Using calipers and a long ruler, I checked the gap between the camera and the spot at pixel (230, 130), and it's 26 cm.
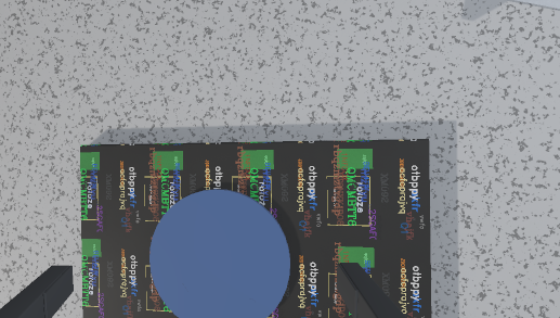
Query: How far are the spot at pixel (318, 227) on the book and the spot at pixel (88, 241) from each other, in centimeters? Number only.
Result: 15.6
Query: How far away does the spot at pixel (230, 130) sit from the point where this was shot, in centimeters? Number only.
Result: 26
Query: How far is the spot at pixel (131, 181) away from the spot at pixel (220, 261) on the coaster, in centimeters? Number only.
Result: 7.9
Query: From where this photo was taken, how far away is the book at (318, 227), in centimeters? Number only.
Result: 24.7
